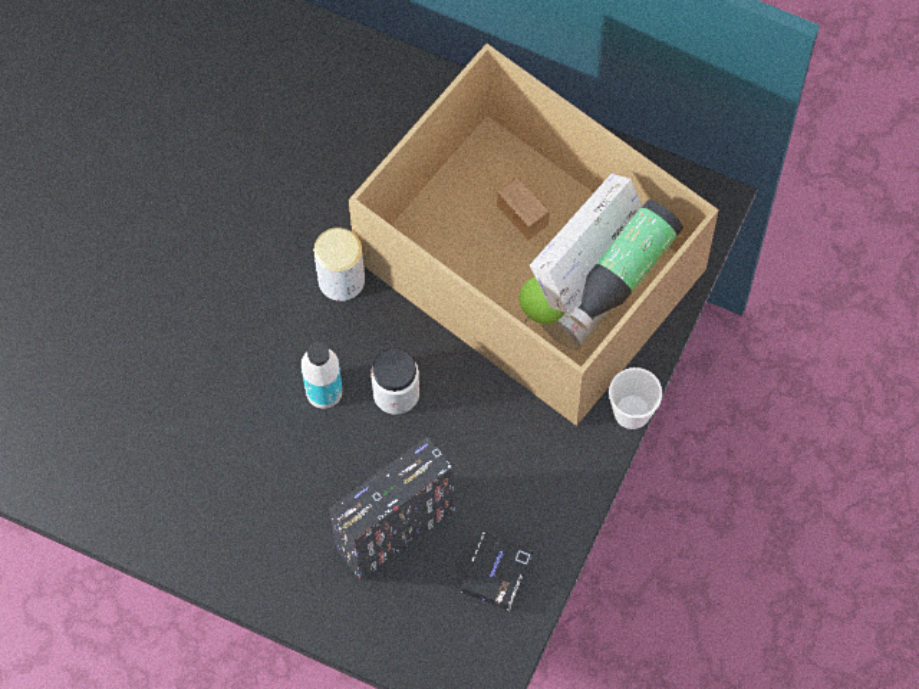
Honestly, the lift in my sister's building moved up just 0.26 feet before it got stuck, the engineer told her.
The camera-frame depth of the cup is 12.6 feet.
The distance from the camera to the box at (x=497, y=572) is 12.3 feet.
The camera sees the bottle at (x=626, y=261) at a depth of 12.1 feet.
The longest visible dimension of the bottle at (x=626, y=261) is 0.7 feet.
